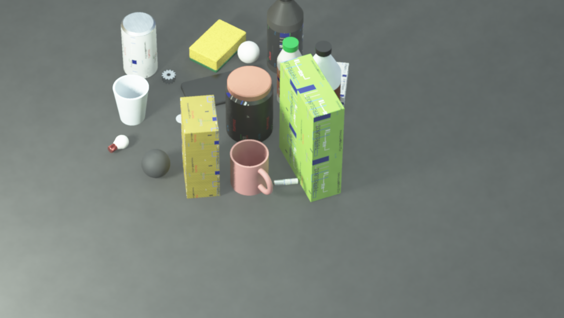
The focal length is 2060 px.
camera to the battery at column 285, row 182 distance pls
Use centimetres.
I'd estimate 381 centimeters.
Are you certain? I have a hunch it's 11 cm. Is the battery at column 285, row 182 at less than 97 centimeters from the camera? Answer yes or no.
No.
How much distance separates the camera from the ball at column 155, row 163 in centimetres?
The camera is 378 centimeters from the ball at column 155, row 163.
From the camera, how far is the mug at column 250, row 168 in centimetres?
It's 374 centimeters away.
